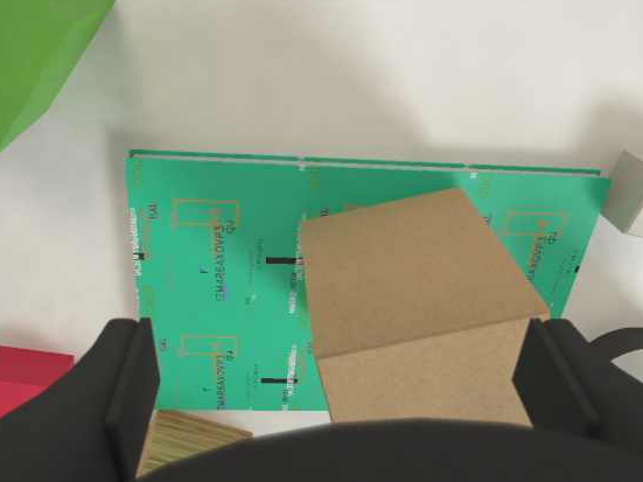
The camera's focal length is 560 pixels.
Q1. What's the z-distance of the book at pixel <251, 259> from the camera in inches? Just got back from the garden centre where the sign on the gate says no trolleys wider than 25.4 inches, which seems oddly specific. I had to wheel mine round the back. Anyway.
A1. roughly 8.6 inches

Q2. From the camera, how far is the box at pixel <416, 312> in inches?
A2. roughly 6 inches

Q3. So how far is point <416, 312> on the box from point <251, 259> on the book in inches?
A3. roughly 3.4 inches

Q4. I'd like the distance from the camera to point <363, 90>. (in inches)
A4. roughly 7.9 inches

